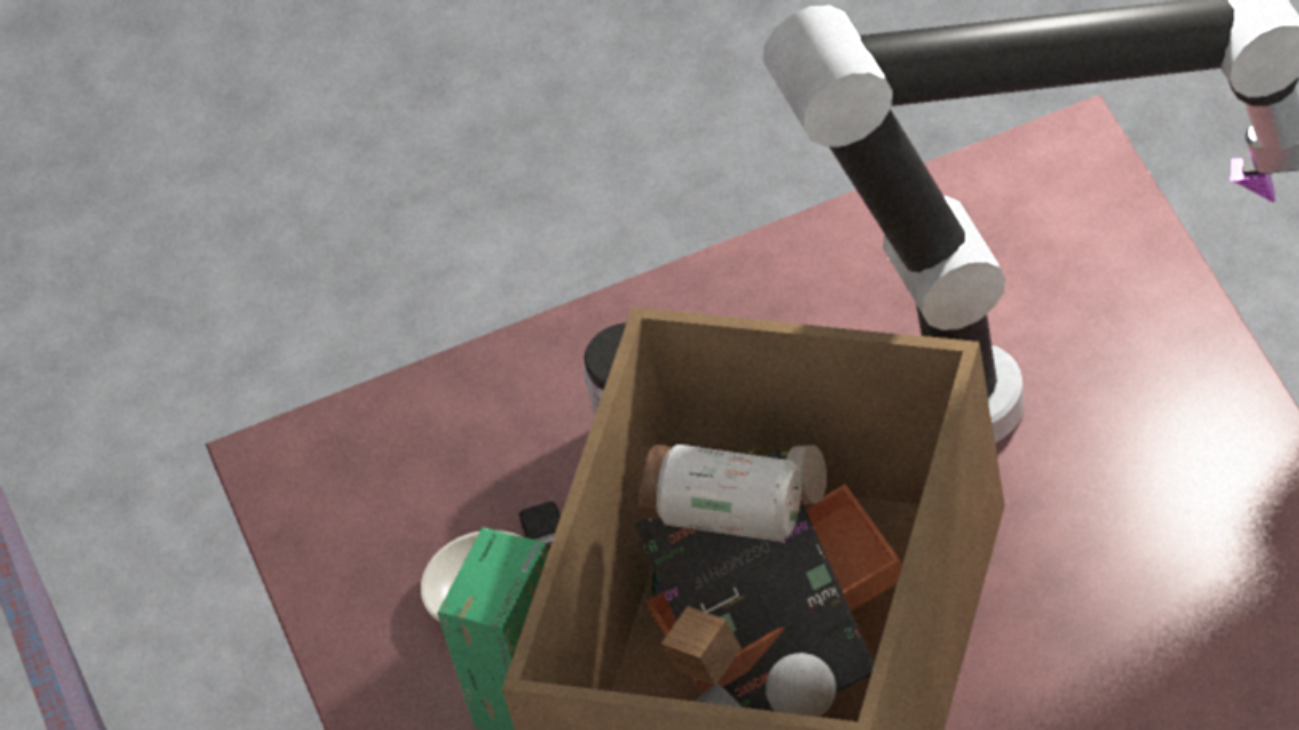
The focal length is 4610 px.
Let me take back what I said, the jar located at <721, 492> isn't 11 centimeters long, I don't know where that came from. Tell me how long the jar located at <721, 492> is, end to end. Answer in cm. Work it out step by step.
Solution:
Depth ≈ 377.4 cm
Edge pixels: (642, 480), (798, 503)
Size in pixels = √((798 − 642)² + (503 − 480)²) = 158 px
True size = depth × size in pixels / focal length = 377.4 × 158 / 4610 = 12.9 cm
